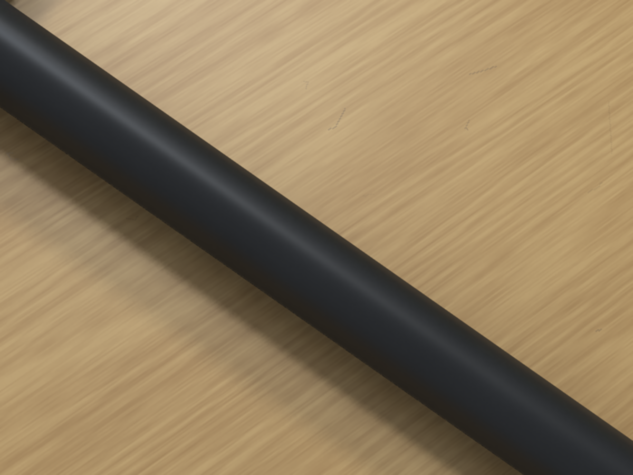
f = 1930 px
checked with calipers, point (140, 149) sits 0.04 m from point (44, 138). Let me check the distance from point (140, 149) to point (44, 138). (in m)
0.04
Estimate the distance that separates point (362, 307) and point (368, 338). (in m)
0.01
